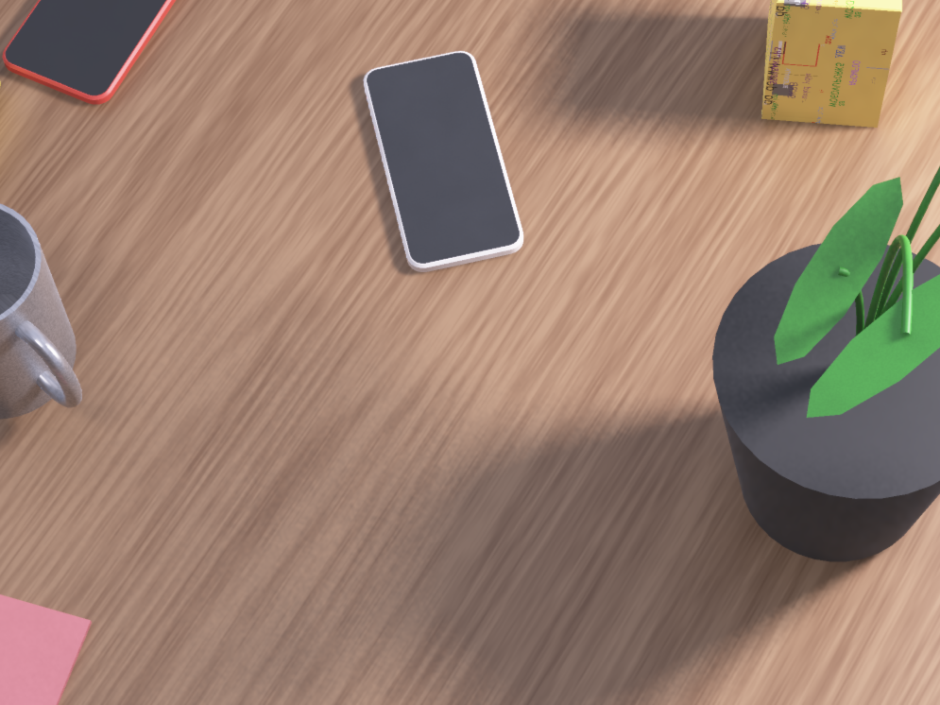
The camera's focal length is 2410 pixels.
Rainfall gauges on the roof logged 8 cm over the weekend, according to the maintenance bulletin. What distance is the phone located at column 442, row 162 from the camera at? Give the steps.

Physical size ≈ 6.9 cm
Opposite edges: (385, 175), (498, 147)
Size in the image = √((498 - 385)² + (175 - 147)²) = 116 px
Depth = focal length × physical size / size in the image = 2410 × 6.9 / 116 = 143.4 cm
